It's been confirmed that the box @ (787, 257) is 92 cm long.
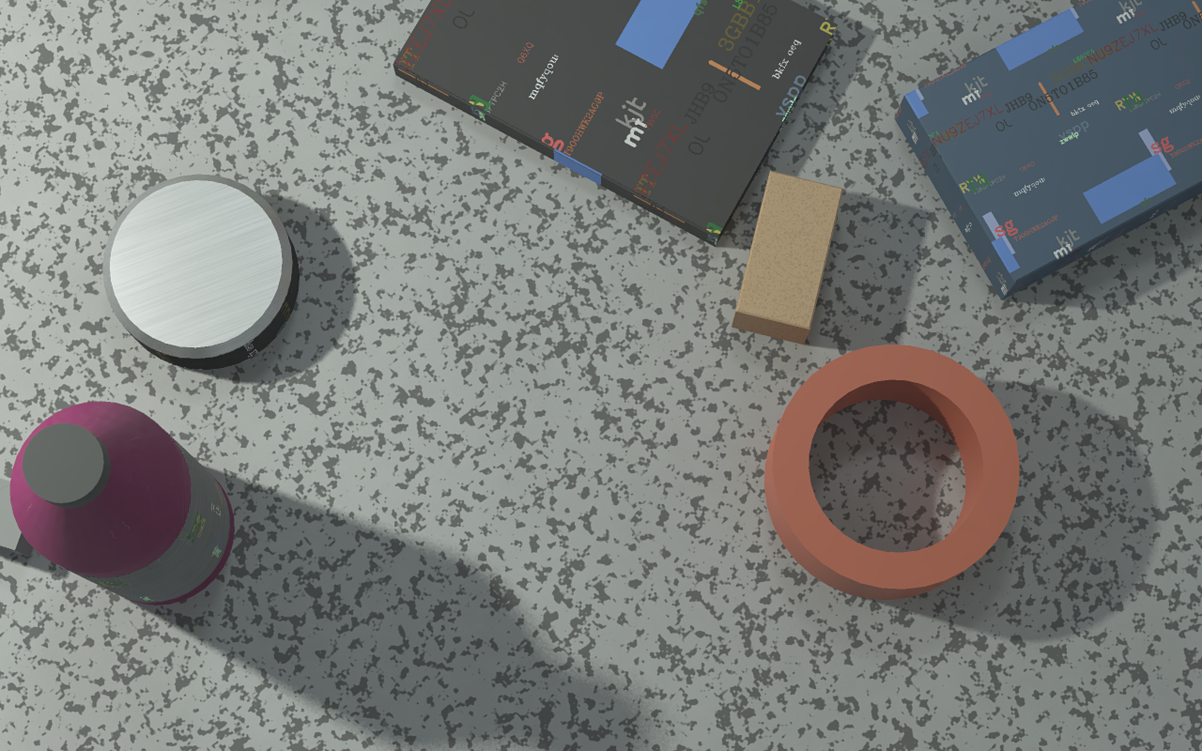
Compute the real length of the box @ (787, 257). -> I think there's been a mix-up: it looks like 7.2 cm, not 92 cm.
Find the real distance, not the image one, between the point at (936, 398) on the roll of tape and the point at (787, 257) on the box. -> Roughly 9.1 cm in a straight line.
